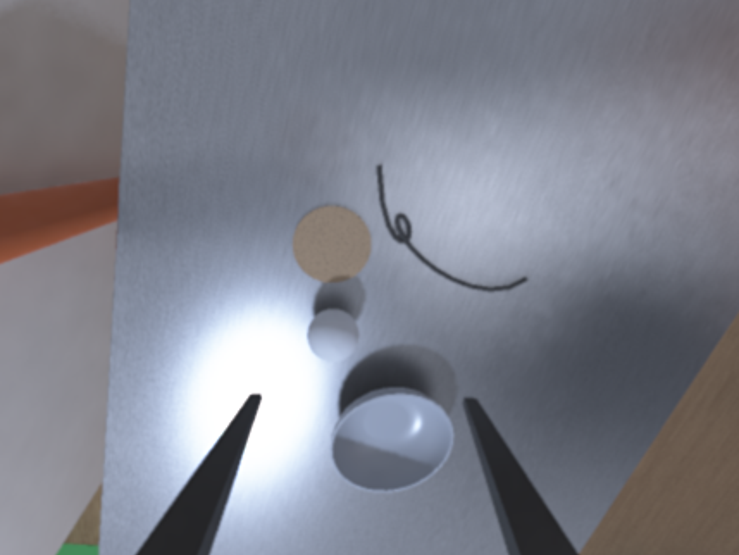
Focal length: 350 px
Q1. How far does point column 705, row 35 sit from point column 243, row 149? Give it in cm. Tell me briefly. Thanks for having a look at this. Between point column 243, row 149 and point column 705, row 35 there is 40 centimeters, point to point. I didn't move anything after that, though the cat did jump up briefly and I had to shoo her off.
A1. Measured in 3D, the distance from point column 243, row 149 to point column 705, row 35 is 40 centimeters.

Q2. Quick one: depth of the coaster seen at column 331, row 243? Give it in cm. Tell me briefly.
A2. The z-distance from the camera to the coaster seen at column 331, row 243 is 32 centimeters.

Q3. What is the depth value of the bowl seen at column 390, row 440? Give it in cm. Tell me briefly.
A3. Along the camera's viewing axis, the bowl seen at column 390, row 440 is 41 centimeters out.

